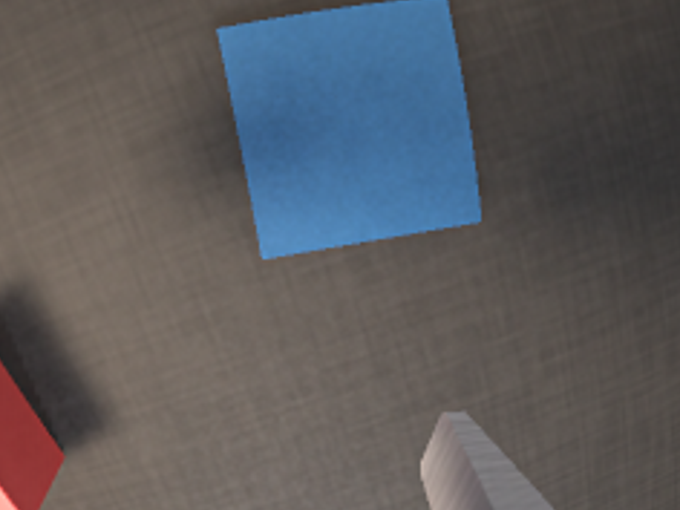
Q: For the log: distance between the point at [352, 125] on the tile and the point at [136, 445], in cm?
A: about 12.9 cm
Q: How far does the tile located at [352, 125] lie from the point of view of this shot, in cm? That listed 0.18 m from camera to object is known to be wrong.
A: about 19 cm
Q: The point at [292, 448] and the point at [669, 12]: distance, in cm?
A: about 20.7 cm
